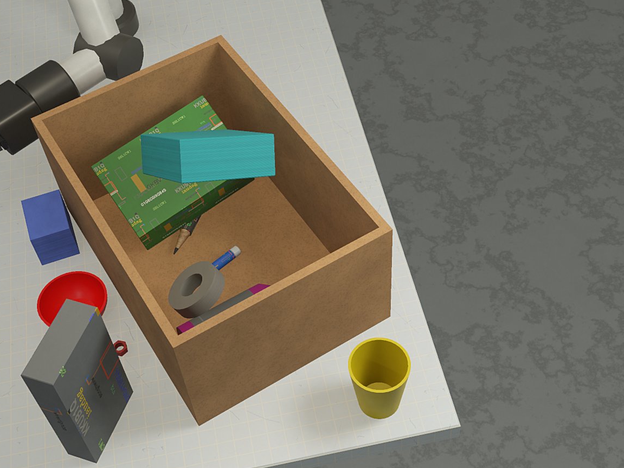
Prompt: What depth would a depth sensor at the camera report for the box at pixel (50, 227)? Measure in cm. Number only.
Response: 116.5

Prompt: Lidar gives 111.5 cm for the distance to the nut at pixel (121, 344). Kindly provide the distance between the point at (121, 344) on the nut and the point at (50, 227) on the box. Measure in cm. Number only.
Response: 17.8

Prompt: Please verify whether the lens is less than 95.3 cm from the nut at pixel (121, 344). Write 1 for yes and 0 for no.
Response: 0

